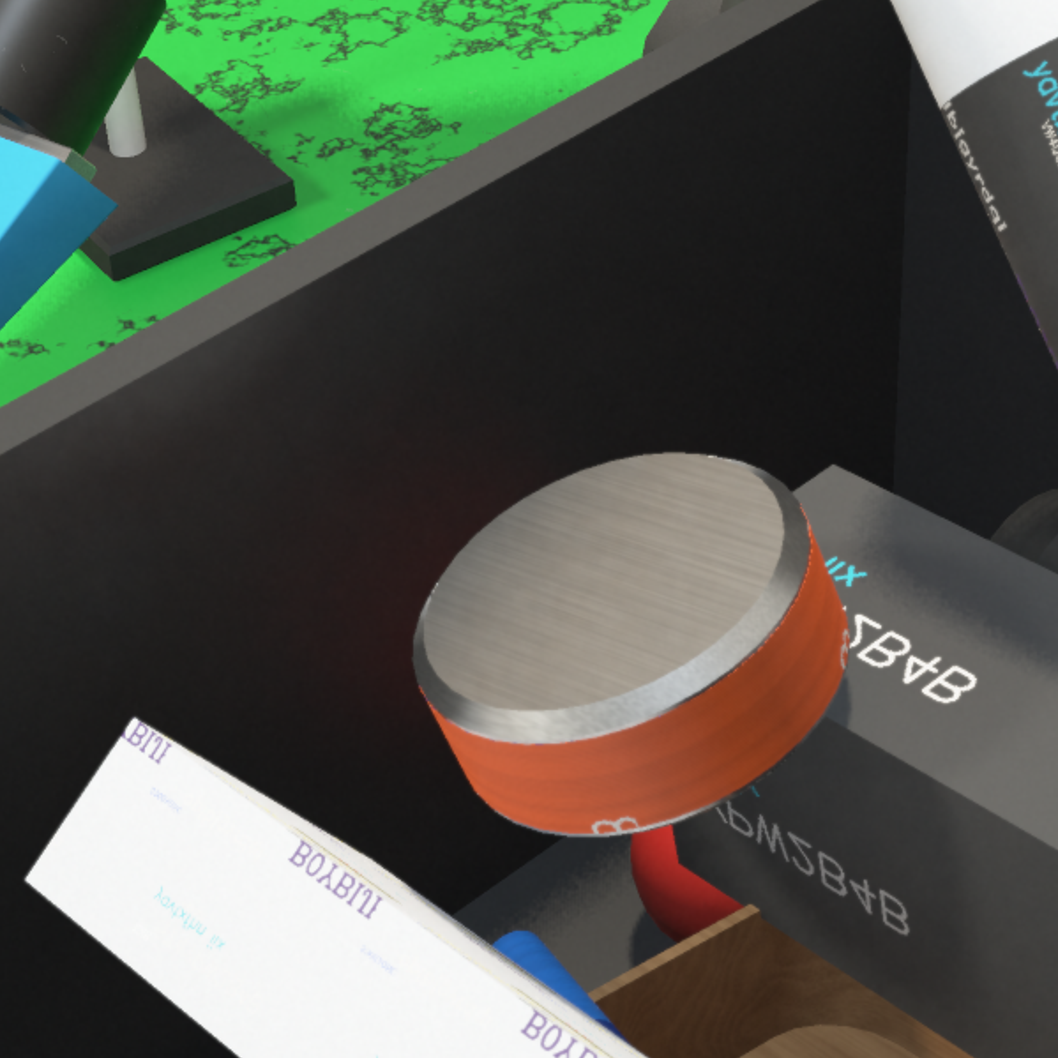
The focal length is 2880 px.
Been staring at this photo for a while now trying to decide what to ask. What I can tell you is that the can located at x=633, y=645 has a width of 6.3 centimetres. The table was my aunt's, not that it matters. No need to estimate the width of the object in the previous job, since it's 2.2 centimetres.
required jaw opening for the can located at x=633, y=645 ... 6.3 centimetres
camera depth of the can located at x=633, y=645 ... 42.9 centimetres
